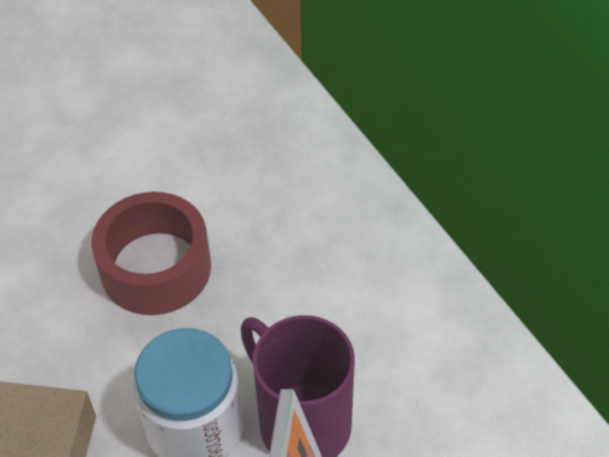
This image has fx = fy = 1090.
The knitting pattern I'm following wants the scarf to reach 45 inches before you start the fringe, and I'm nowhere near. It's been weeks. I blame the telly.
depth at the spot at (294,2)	87 inches
